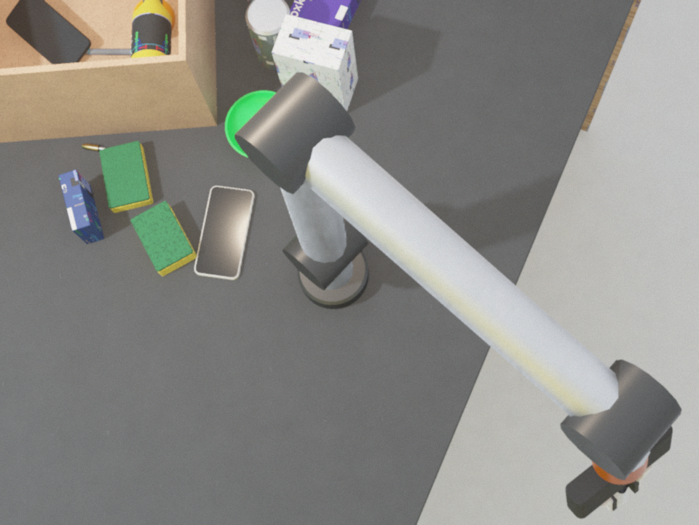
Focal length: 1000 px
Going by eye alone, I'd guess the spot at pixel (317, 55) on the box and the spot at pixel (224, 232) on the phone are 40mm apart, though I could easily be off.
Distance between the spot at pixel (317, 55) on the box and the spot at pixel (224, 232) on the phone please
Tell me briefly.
Looks like 299mm.
